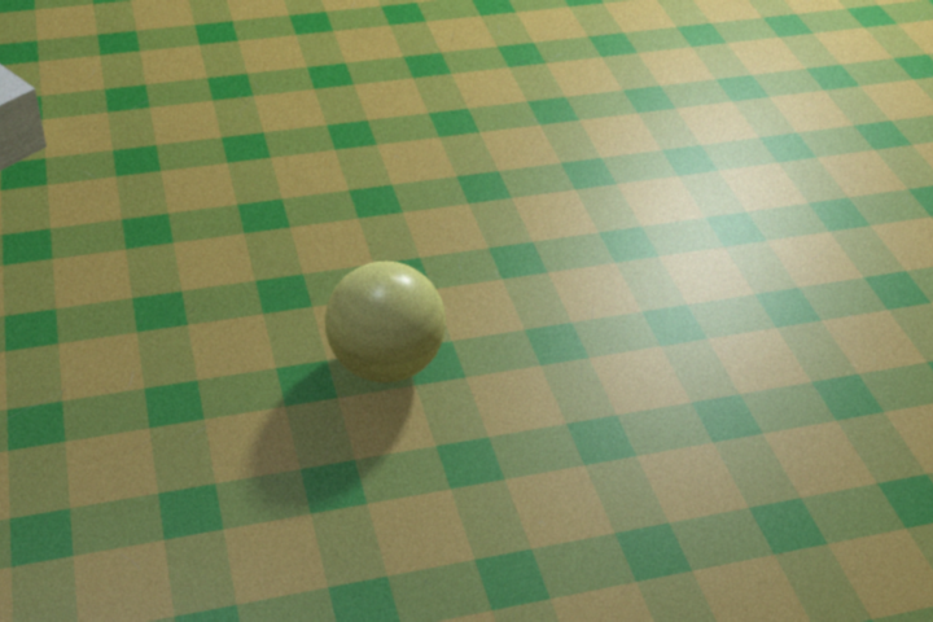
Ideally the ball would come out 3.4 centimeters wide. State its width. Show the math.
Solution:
Distance from the camera ~ 39.6 cm
Edge pixels: (325, 322), (445, 322)
Size in the image = 445 - 325 = 120 px
Focal length ~ 1240 px
Actual size = distance from the camera * size in the image / focal length = 39.6 * 120 / 1240 = 3.8 cm
